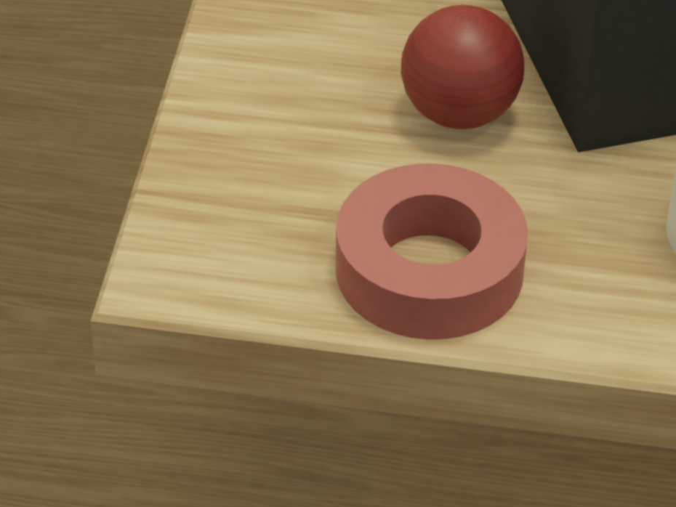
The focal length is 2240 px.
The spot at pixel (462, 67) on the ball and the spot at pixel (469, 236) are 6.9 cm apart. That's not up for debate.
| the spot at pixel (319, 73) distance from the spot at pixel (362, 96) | 2.3 cm |
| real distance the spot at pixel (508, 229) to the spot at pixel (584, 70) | 7.9 cm |
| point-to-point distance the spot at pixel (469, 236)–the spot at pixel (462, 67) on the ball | 6.9 cm |
